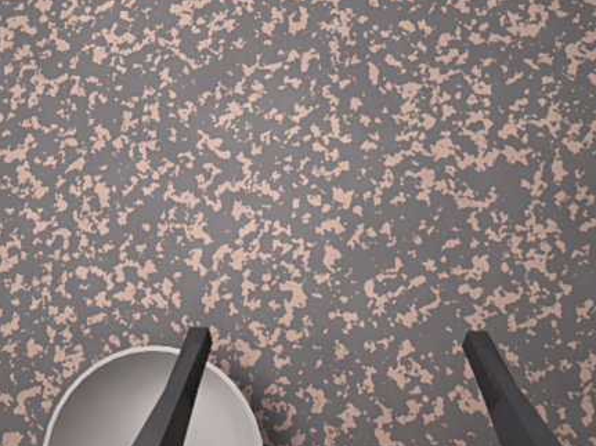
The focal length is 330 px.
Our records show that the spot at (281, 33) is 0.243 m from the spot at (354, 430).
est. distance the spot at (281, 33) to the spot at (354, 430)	0.243 m
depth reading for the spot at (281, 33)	0.222 m
